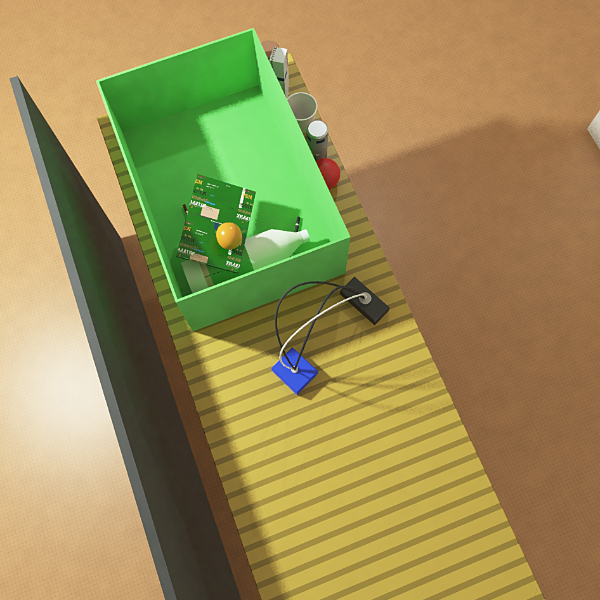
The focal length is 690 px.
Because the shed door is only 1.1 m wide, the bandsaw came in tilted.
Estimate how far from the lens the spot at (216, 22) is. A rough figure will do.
~2.8 m
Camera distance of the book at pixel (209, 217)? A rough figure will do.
~1.6 m
